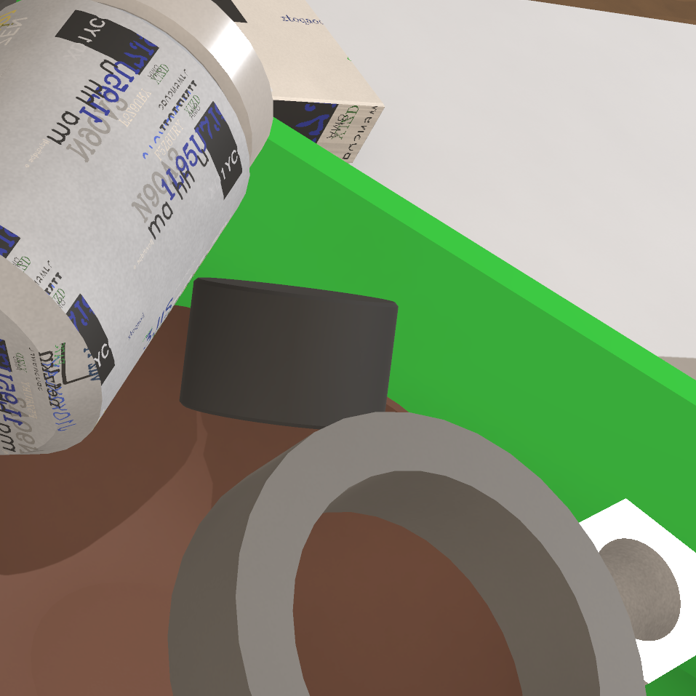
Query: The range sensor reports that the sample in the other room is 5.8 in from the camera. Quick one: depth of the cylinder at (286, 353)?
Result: 21.3 in
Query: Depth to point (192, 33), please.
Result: 19.8 in
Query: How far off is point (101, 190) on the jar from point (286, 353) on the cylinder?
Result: 3.3 in
